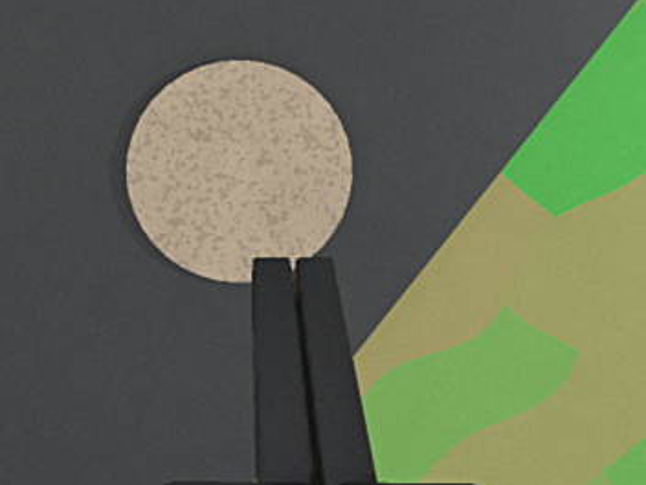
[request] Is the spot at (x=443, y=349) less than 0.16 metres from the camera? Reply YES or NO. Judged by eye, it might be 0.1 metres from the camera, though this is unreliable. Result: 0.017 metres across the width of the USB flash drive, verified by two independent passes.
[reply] NO.
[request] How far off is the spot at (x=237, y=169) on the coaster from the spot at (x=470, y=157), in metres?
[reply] Approx. 0.11 metres.
